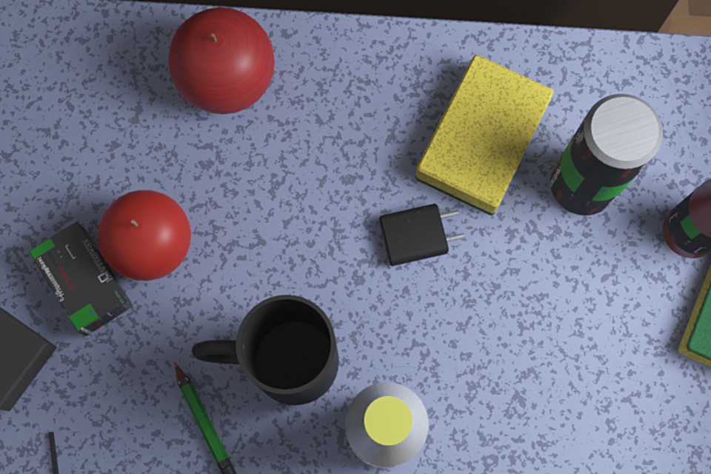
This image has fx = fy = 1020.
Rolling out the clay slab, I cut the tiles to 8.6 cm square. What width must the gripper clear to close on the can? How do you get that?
Depth ≈ 69.8 cm
Endpoints: (577, 129), (632, 179)
Size in pixels = √((632 - 577)² + (179 - 129)²) = 74 px
Physical size = depth × size in pixels / focal length = 69.8 × 74 / 1020 = 5.1 cm
